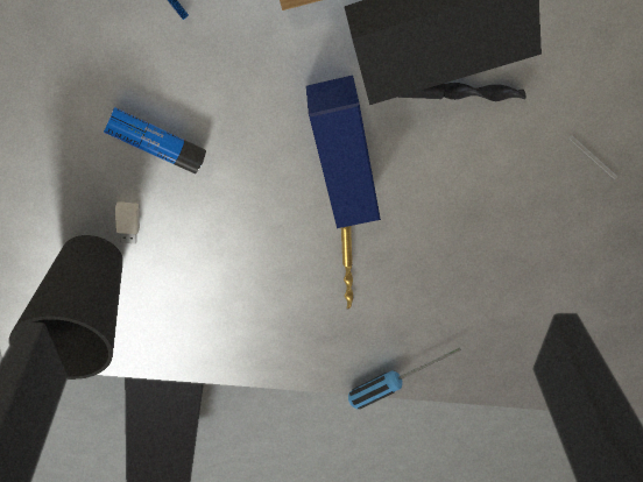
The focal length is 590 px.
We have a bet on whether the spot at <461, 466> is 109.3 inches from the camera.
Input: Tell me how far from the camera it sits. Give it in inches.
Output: Estimated at 93.6 inches.
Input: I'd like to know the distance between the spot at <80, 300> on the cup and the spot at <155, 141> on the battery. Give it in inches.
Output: 4.7 inches or so.
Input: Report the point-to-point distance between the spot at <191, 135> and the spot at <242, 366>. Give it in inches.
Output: Estimated: 10.1 inches.
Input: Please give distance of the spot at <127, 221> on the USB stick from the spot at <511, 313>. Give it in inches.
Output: Roughly 13.5 inches in a straight line.
